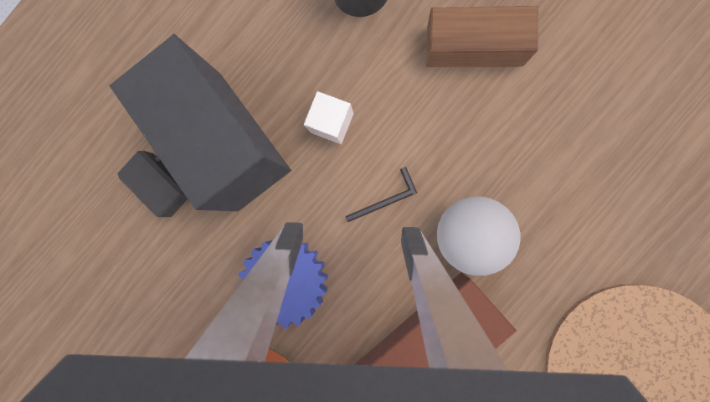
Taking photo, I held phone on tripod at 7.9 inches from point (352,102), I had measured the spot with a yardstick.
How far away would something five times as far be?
It works out to 39.5 inches.
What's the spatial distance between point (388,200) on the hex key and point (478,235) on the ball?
2.1 inches
